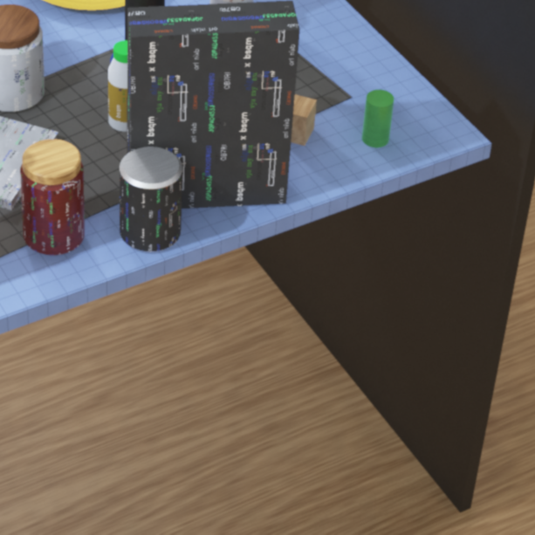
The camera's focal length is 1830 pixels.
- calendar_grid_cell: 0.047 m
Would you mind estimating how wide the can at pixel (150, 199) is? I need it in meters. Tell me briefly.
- Width-wise, the can at pixel (150, 199) comes in at 0.07 m.
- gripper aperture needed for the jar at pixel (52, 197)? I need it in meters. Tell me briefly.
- The jar at pixel (52, 197) has a width of 0.07 m.
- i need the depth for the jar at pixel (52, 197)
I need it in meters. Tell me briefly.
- The camera sees the jar at pixel (52, 197) at a depth of 2.12 m.
